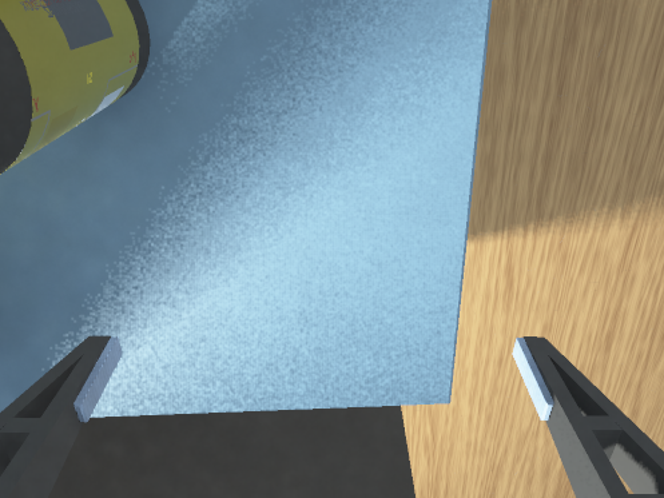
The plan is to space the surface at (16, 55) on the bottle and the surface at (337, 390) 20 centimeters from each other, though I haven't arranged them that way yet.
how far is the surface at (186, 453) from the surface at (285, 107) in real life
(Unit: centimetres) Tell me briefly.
Straight line: 56 centimeters.
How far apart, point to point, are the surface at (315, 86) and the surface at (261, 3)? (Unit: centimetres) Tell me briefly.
About 4 centimeters apart.
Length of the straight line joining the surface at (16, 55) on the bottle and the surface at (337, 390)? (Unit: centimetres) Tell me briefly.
The distance is about 26 centimeters.
